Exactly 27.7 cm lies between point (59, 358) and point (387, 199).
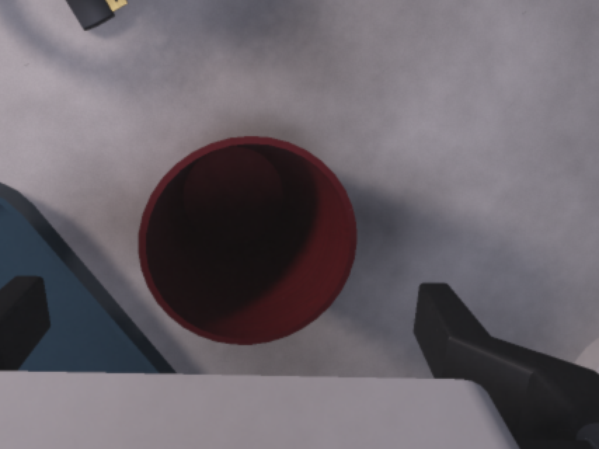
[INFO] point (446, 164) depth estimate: 40.2 cm
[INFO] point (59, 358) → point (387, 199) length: 27.7 cm
